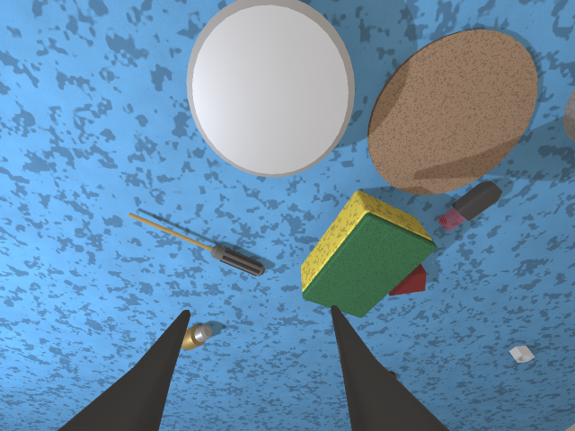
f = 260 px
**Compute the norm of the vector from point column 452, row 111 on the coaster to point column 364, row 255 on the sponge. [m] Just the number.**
0.107

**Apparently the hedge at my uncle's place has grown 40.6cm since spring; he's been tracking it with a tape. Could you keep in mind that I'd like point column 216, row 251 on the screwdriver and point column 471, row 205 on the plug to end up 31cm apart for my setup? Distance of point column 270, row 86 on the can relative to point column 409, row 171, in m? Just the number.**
0.115

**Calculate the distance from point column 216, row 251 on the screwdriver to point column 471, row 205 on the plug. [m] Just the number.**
0.199

